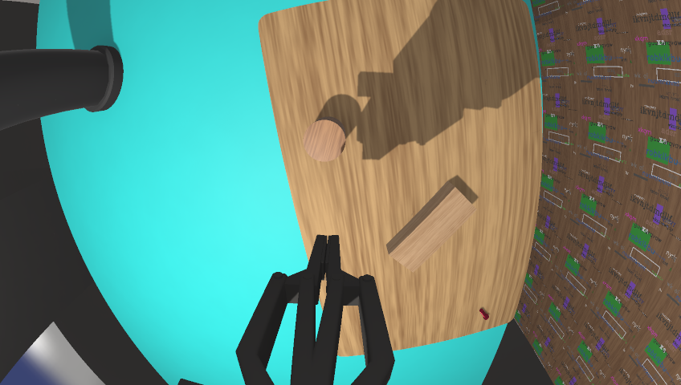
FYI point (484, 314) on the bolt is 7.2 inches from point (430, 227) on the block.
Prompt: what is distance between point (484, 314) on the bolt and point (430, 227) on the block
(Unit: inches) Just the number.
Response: 7.2

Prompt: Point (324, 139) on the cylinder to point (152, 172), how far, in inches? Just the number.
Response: 8.2

